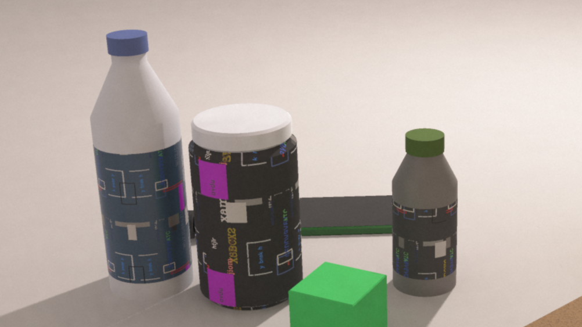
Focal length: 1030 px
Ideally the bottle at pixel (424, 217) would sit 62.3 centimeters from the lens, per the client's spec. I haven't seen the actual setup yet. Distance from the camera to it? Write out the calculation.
True size: about 5.0 cm
Edges: (392, 212), (457, 212)
Apparent size = 457 - 392 = 65 px
Depth = focal length * true size / apparent size = 1030 * 5.0 / 65 = 79.2 cm
